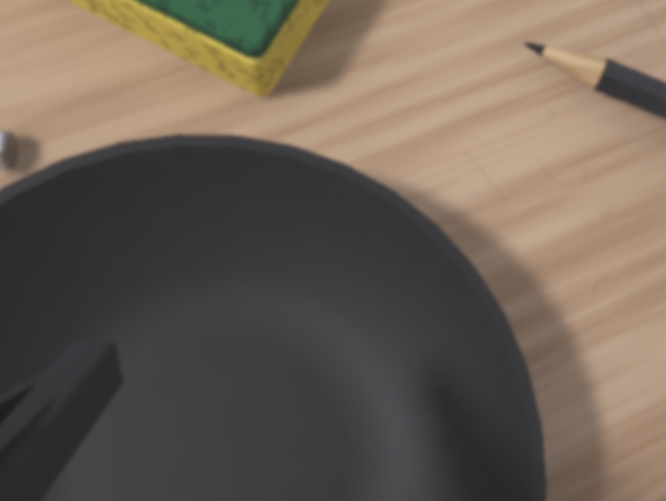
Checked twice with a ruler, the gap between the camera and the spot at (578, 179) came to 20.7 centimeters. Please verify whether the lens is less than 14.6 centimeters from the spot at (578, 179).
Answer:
nope
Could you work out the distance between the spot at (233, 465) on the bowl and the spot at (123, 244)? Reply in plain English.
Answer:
A string stretched from the spot at (233, 465) on the bowl to the spot at (123, 244) would measure 5.8 centimeters.
